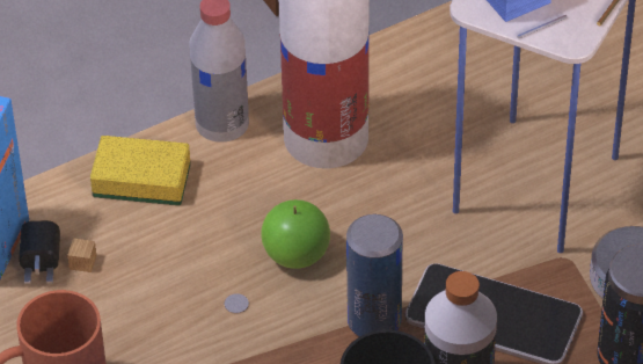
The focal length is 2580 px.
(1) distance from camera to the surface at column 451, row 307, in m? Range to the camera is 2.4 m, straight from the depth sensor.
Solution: 2.4 m
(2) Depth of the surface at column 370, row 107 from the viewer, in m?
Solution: 2.76 m
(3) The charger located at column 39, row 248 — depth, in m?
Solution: 2.59 m
